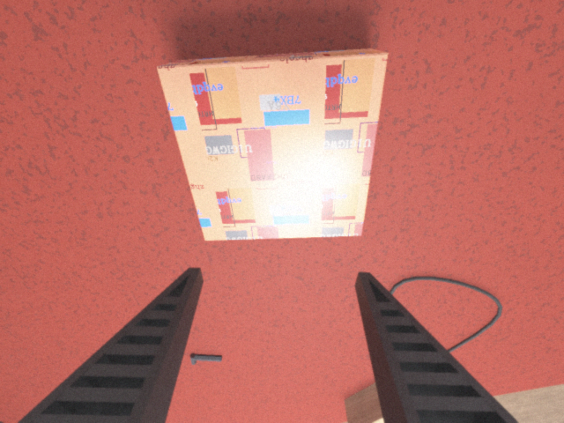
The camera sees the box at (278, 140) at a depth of 163 mm.
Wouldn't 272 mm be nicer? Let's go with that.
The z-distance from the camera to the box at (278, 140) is 163 mm.
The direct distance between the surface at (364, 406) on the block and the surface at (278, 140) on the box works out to 436 mm.
